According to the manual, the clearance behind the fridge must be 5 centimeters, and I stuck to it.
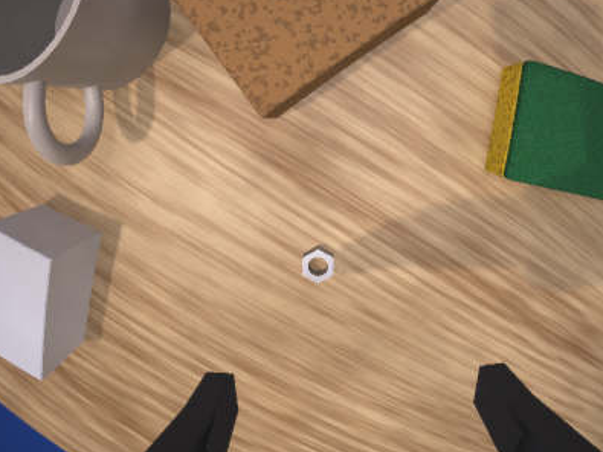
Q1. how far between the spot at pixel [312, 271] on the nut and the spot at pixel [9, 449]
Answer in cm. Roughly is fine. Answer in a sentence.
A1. Measured in 3D, the distance from the spot at pixel [312, 271] on the nut to the spot at pixel [9, 449] is 205 centimeters.

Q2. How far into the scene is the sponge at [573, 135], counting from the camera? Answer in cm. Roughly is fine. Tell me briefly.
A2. The depth of the sponge at [573, 135] is 17 centimeters.

